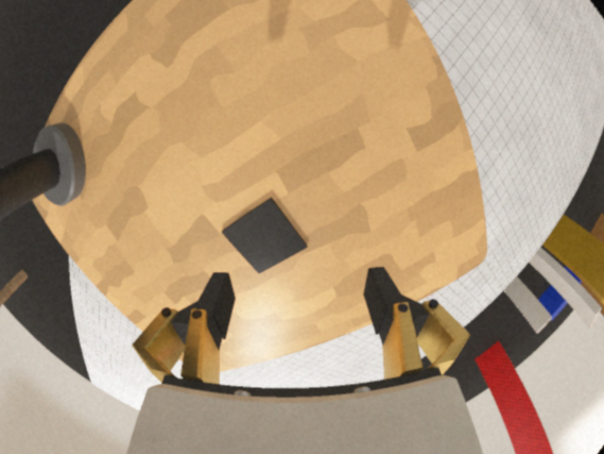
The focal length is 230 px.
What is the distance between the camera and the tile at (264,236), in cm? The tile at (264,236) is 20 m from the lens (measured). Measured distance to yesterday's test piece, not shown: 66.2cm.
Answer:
About 19.6cm, going by the photo. Is 20 m a typo?
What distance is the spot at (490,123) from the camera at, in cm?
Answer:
Approx. 15.4cm
